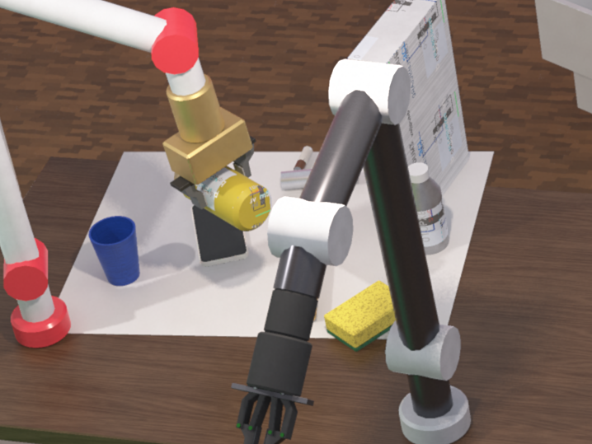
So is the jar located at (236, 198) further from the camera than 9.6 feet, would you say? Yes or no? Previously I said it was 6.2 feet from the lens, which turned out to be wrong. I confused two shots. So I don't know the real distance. yes
